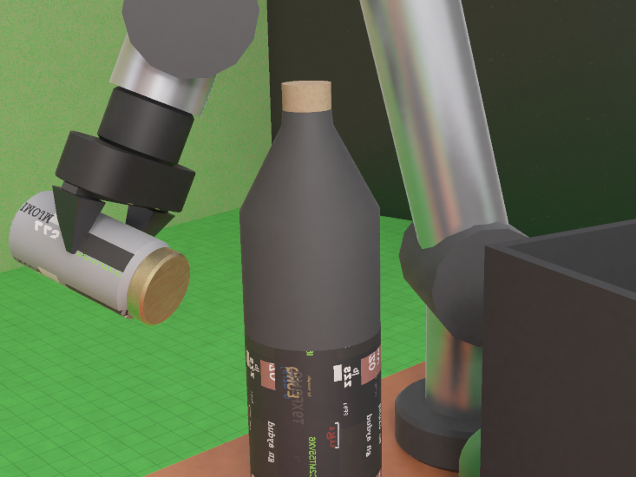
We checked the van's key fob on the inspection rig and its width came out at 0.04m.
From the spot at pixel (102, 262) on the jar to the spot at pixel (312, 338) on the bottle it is 0.18m.
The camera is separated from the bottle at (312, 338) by 0.565m.
